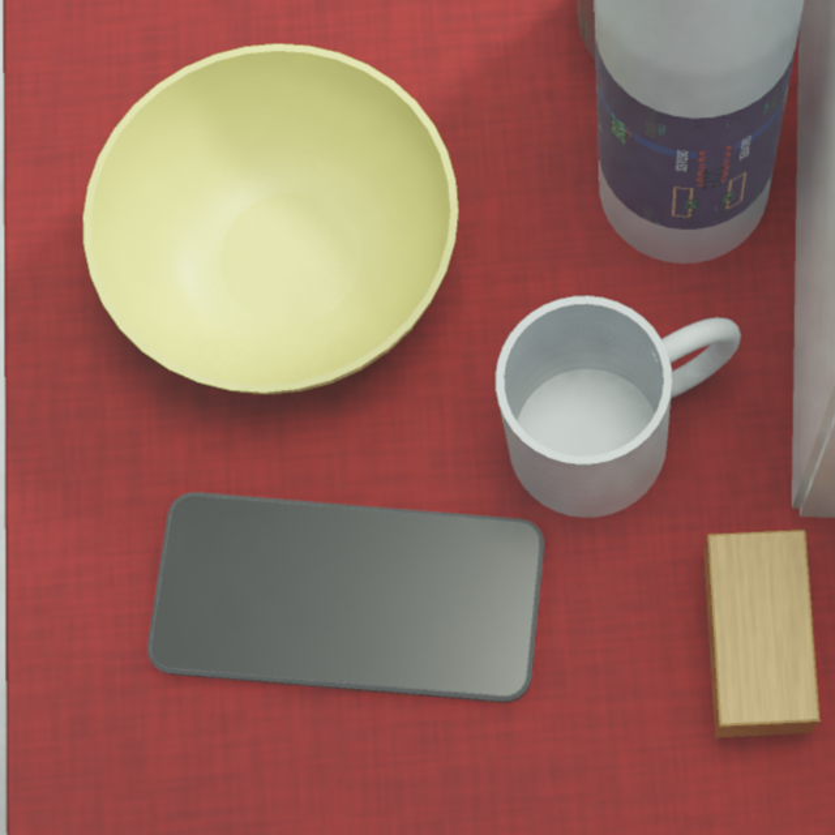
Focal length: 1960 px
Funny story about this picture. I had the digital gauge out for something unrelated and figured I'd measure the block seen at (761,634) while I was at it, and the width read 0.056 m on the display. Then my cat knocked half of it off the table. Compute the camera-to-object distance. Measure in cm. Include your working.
True size ≈ 5.6 cm, as given
Endpoints: (710, 636), (812, 630)
Size in the image = √((812 − 710)² + (636 − 630)²) = 102 px
Depth = focal length × true size / size in the image = 1960 × 5.6 / 102 = 107.6 cm
